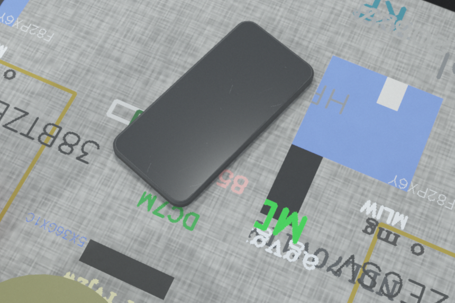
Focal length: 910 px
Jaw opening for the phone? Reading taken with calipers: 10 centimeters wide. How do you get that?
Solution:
Real span ≈ 10.0 cm (given)
Answer: 10.0 cm
